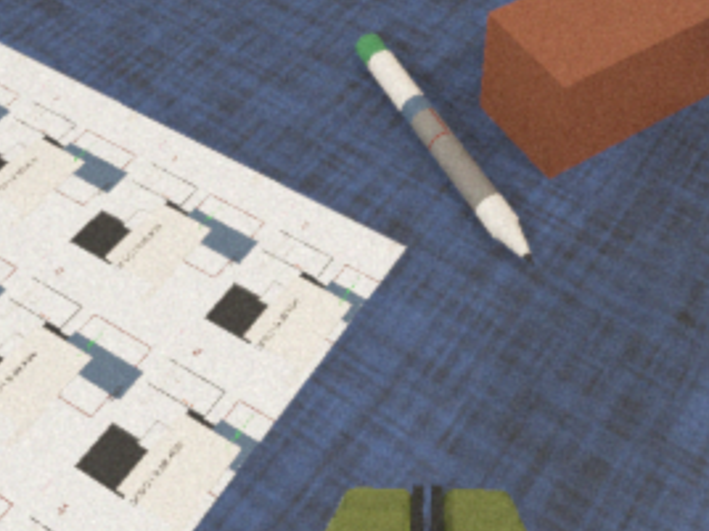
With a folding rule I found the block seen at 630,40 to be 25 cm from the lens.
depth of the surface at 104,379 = 24.3 cm
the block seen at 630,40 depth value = 25 cm
